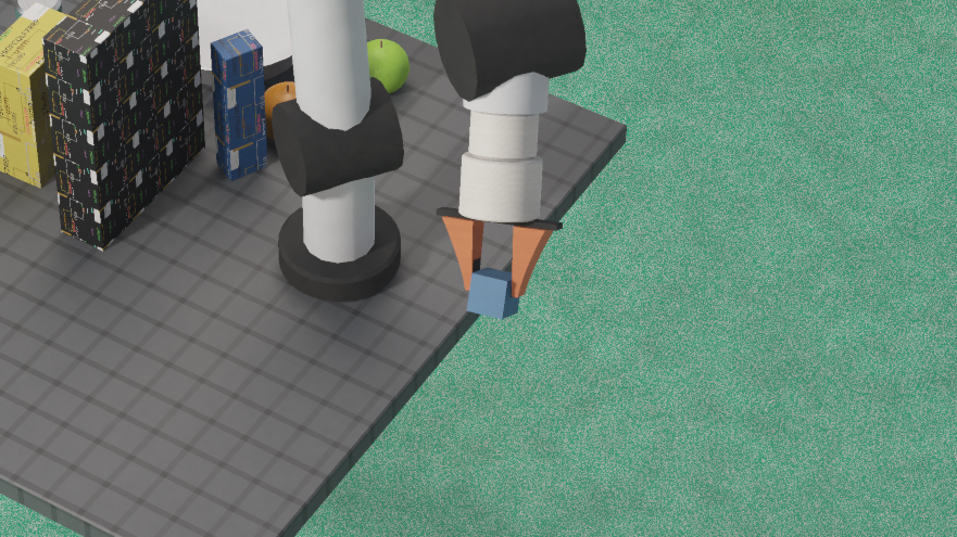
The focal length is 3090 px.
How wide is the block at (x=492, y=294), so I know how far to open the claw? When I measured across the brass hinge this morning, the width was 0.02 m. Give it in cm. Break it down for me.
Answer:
Distance ≈ 285.9 cm
Opposite edges: (469, 289), (510, 295)
Size in pixels = sqrt((510 - 469)^2 + (295 - 289)^2) = 41 px
Actual size = distance * size in pixels / focal length = 285.9 * 41 / 3090 = 3.8 cm
